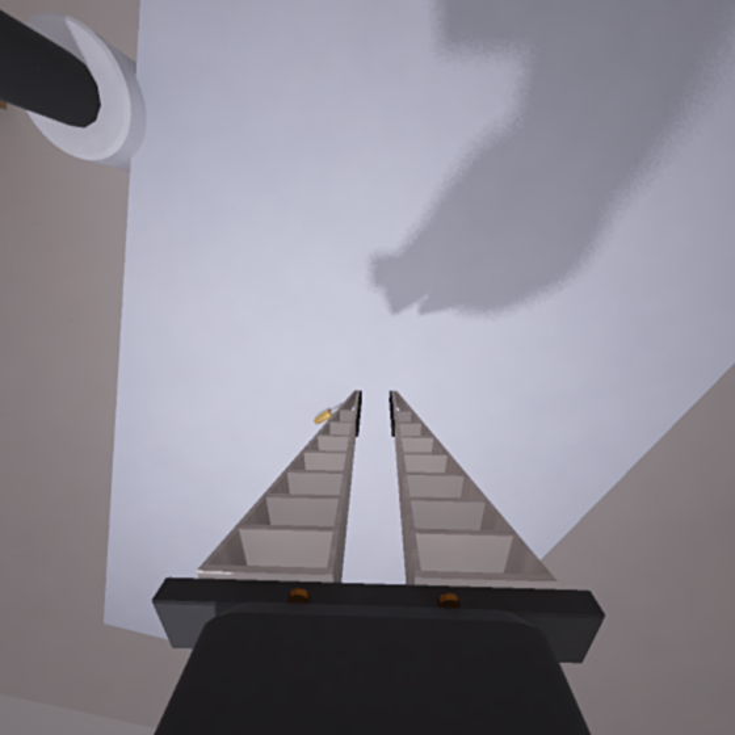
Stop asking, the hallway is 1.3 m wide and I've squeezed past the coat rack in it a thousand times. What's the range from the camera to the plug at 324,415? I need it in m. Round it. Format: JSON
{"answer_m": 0.34}
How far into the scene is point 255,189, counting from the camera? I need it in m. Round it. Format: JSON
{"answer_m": 0.27}
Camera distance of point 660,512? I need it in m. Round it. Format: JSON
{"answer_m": 1.48}
